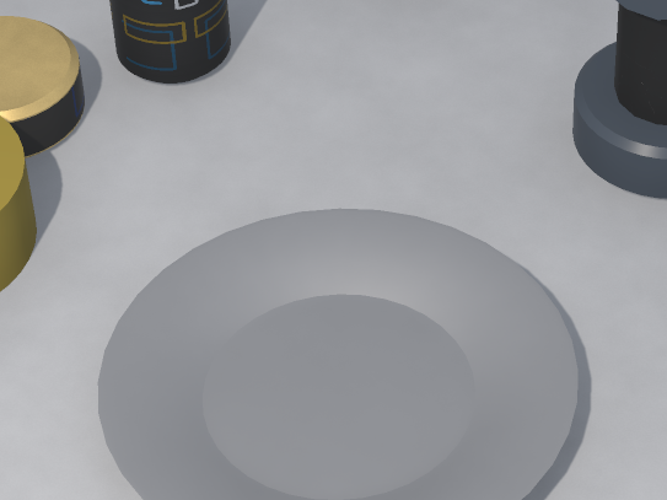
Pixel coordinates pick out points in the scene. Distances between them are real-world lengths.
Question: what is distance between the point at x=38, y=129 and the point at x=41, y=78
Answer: 2.8 centimetres

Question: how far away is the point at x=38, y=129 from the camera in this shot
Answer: 124.7 centimetres

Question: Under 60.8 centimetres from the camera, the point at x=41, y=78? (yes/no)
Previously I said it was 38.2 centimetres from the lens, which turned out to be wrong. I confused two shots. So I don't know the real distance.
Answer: no

